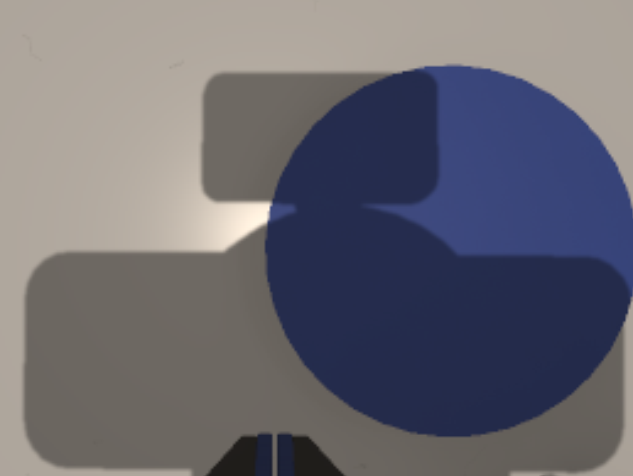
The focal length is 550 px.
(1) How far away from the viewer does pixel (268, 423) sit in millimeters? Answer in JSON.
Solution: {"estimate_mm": 147}
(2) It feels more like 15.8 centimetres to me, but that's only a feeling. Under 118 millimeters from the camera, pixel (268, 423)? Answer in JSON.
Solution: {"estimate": false}
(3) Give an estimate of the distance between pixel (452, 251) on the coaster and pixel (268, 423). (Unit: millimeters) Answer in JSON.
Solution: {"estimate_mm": 64}
